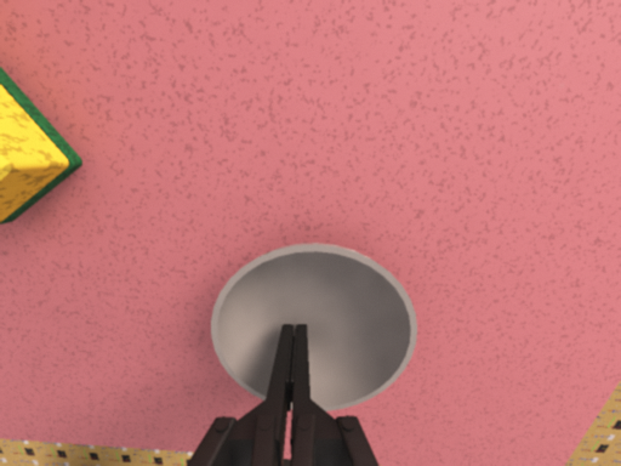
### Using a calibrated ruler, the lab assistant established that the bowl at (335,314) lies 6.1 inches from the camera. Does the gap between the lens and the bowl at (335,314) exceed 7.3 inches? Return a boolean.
False

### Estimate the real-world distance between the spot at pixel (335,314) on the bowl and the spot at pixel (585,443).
The spot at pixel (335,314) on the bowl and the spot at pixel (585,443) are 101.5 inches apart.

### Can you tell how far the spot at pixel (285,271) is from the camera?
Seen from the camera, the spot at pixel (285,271) lies at a depth of 5.7 inches.

